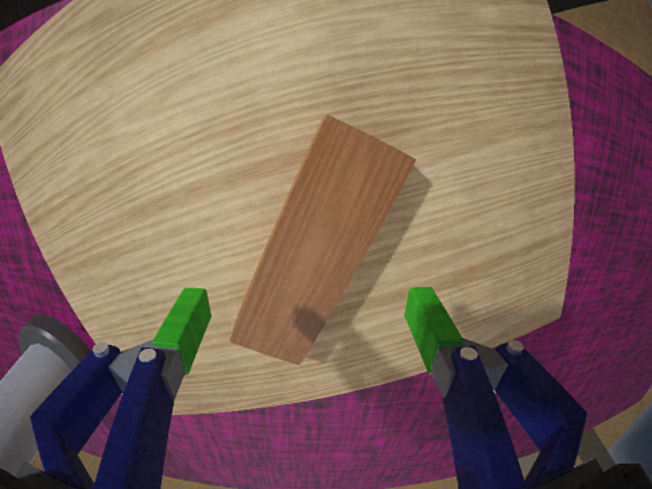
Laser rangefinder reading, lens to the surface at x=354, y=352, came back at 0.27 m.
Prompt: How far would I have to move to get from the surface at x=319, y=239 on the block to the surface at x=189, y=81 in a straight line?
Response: Approx. 0.137 m

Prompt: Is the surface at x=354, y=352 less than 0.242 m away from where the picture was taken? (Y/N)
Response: N

